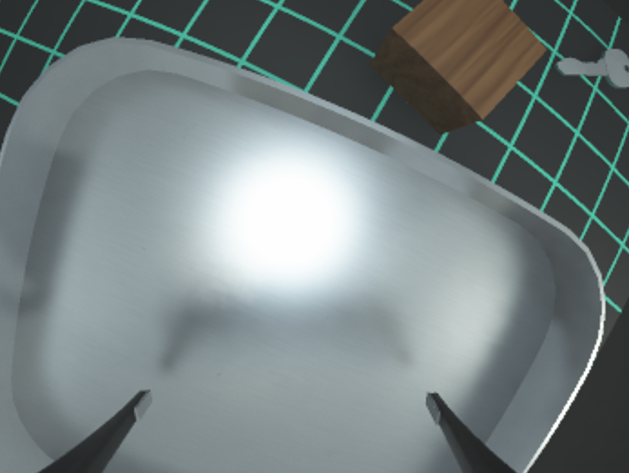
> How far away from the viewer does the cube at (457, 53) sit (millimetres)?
The depth is 111 mm.
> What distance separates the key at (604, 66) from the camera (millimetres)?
Estimated at 149 mm.
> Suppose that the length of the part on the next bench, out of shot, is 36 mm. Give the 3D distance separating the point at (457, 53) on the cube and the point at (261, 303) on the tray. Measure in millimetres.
I'd say 114 mm.
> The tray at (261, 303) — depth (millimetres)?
About 154 mm.
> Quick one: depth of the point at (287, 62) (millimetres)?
Close to 147 mm.
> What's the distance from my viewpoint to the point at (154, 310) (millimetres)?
Maybe 152 mm.
